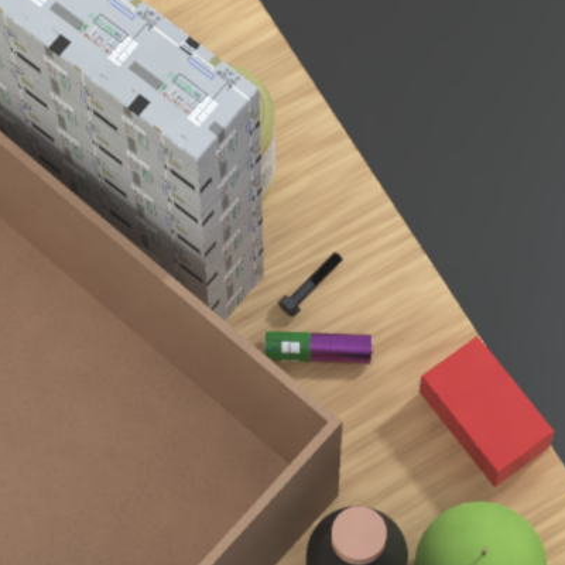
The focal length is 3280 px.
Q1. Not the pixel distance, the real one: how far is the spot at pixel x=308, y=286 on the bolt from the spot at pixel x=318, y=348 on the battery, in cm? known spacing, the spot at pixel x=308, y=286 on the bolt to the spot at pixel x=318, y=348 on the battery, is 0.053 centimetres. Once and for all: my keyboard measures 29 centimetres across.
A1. That 0.053 centimetres doesn't fit this picture. I'd estimate 4 centimetres.

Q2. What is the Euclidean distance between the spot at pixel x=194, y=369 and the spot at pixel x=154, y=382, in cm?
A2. about 4 centimetres

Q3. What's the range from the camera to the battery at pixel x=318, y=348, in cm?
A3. about 200 centimetres

